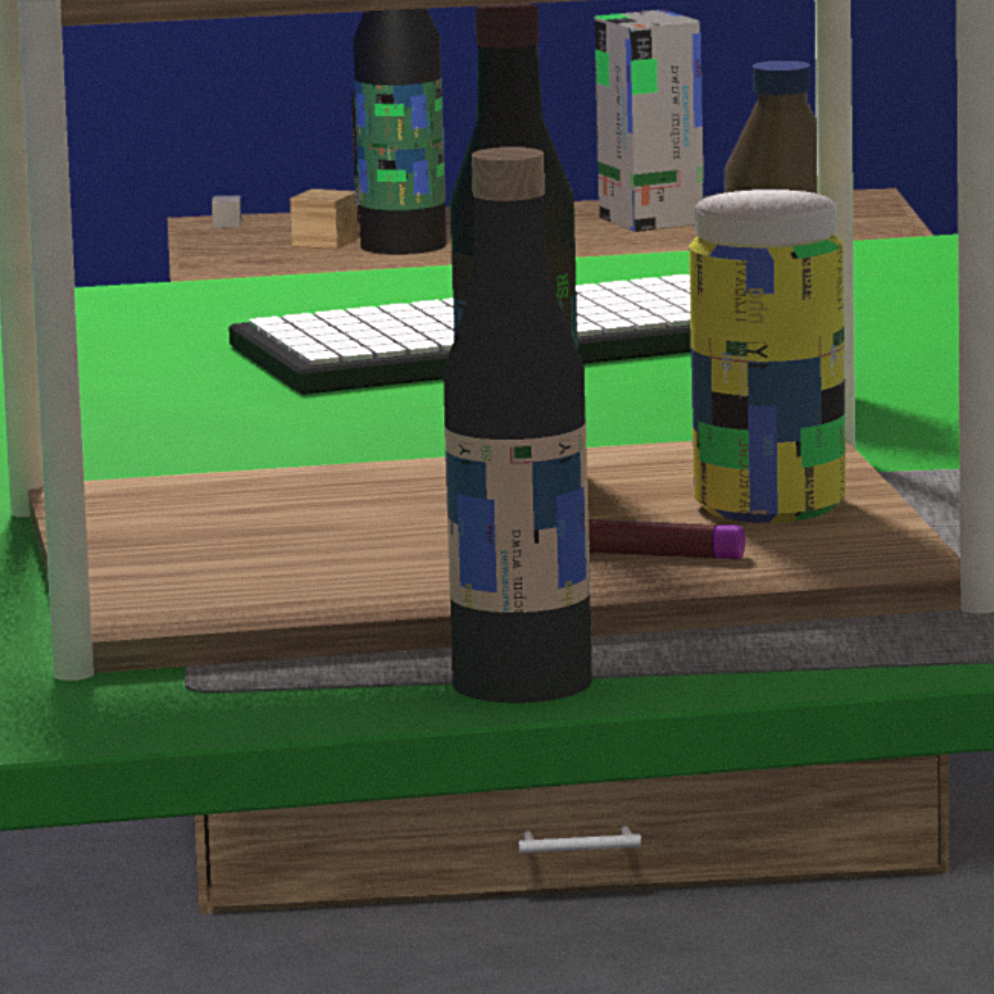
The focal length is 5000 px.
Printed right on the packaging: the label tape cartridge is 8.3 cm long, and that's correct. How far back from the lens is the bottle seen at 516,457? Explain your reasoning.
Actual span ≈ 23.5 cm
Endpoints: (507, 149), (523, 701)
Apparent span = √((523 - 507)² + (701 - 149)²) = 552 px
Distance from the camera = focal length · actual span / apparent span = 5000 · 23.5 / 552 = 212.9 cm
